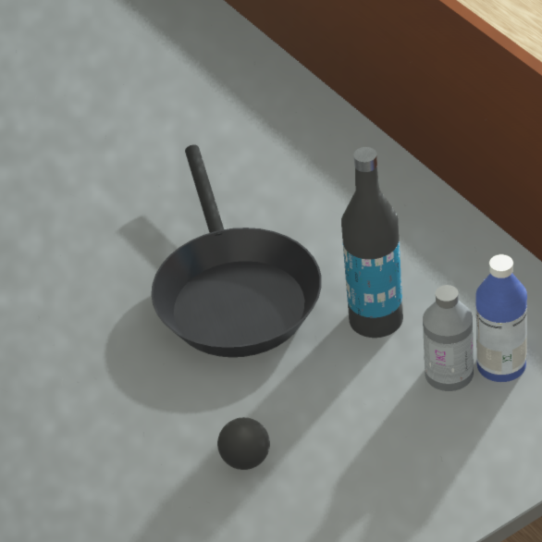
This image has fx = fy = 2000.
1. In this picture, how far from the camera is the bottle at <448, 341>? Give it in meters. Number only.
2.62
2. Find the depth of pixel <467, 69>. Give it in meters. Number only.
3.07
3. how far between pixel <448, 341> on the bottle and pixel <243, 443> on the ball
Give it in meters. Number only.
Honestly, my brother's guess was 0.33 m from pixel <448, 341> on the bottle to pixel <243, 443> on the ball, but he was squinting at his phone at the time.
0.3
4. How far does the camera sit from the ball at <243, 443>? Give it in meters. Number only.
2.57
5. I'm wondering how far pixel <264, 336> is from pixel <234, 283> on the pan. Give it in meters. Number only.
0.12
